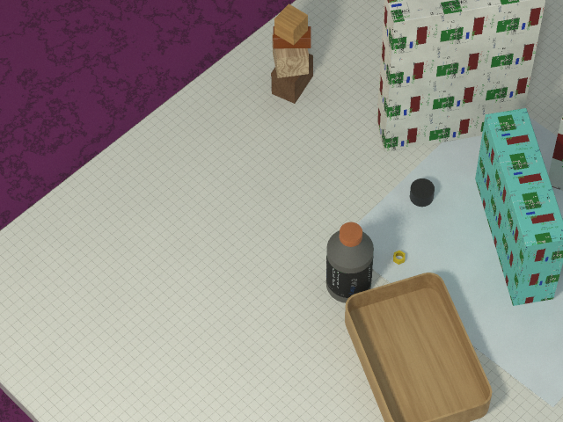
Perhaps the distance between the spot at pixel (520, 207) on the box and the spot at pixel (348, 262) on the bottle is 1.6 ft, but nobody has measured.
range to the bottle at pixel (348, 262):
7 ft
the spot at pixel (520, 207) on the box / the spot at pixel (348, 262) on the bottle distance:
0.8 ft
